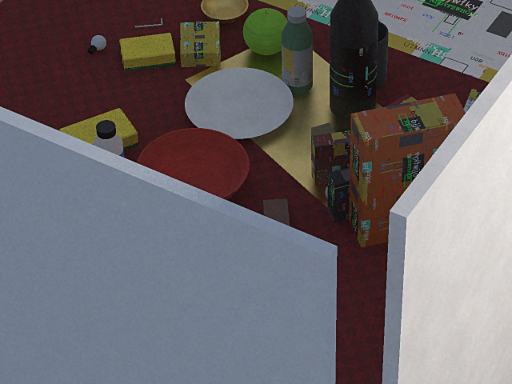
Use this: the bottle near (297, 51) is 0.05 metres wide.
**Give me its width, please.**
0.05 metres

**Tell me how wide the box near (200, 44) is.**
0.07 metres

